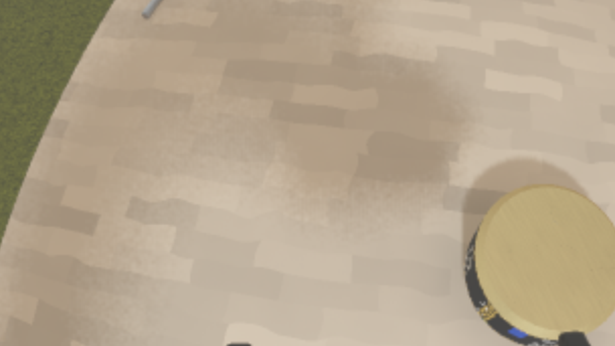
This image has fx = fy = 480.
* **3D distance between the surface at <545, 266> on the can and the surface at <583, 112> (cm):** 13.9
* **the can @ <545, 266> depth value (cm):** 21.2
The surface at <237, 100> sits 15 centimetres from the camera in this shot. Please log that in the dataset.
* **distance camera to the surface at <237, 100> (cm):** 15
